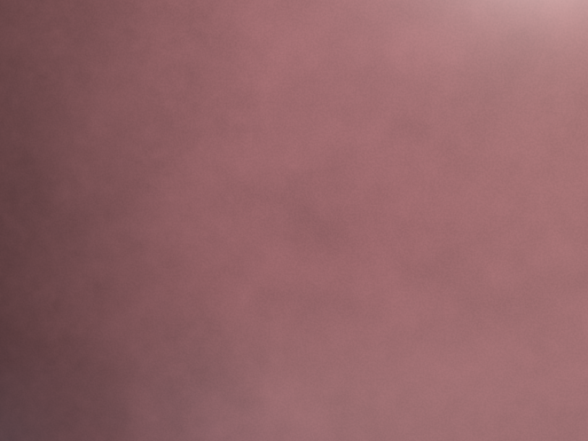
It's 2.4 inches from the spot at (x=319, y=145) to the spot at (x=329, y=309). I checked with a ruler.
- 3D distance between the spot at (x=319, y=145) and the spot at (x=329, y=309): 2.4 inches.
